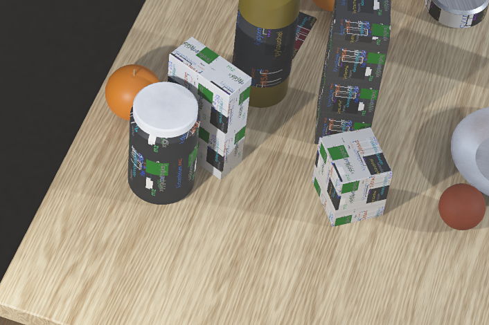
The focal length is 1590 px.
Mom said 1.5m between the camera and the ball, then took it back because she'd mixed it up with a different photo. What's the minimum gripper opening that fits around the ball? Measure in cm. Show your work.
Distance from the camera ≈ 190.2 cm
Opposite edges: (438, 206), (485, 206)
Apparent size = 485 - 438 = 47 px
Actual size = distance from the camera × apparent size / focal length = 190.2 × 47 / 1590 = 5.6 cm
